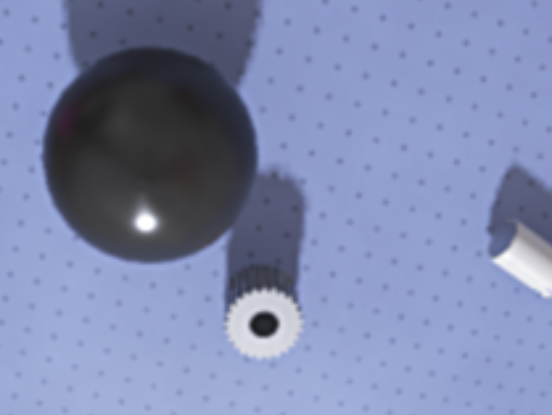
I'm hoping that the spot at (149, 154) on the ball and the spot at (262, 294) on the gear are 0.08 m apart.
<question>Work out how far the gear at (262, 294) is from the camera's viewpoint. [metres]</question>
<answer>0.234</answer>
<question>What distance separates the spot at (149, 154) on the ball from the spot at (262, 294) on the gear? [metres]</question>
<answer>0.068</answer>
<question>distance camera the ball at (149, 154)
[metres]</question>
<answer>0.182</answer>
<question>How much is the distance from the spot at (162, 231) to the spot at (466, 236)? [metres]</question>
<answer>0.109</answer>
